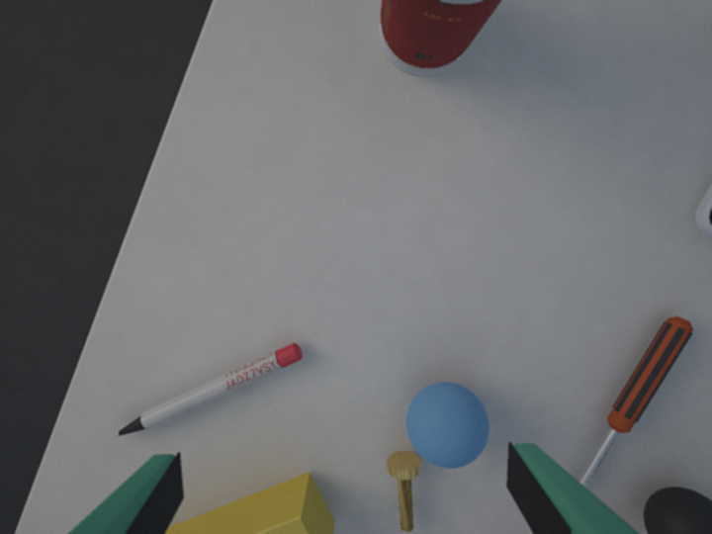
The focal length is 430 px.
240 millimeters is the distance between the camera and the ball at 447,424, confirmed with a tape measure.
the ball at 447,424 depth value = 240 millimeters
